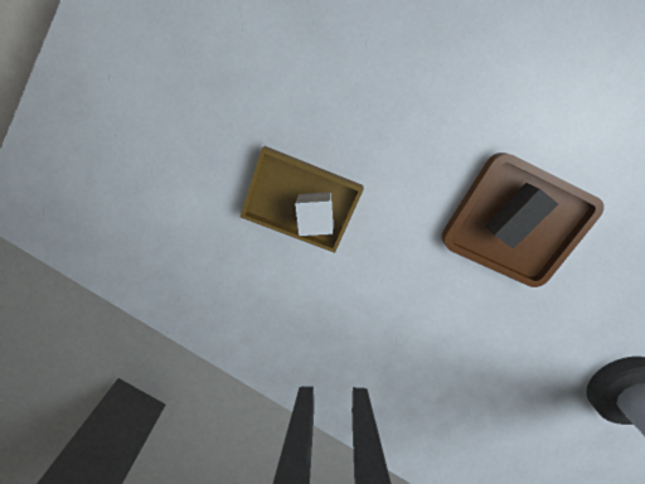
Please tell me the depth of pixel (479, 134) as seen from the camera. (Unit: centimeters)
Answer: Depth: 32.7 cm.
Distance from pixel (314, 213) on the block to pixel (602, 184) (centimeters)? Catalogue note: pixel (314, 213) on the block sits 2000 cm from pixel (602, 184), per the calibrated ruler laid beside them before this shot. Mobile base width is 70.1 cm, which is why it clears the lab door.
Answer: 2000 cm can't be right. It looks like about 27.7 cm.
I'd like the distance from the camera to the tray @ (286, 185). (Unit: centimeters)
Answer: The tray @ (286, 185) sits about 35 cm away.
